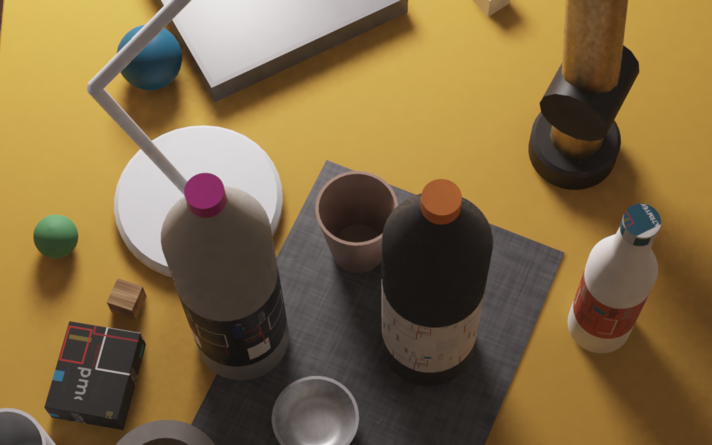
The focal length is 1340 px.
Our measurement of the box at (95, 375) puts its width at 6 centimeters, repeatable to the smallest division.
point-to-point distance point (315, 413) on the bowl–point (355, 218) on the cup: 16 centimeters
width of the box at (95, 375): 6 centimeters
